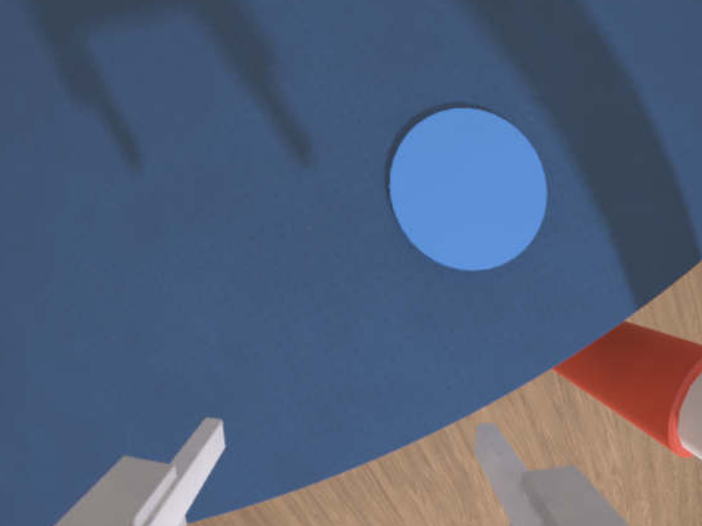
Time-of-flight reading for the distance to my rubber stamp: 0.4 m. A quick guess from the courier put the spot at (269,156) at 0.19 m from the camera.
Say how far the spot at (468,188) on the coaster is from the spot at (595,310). roughly 0.12 m
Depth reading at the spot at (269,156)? roughly 0.233 m
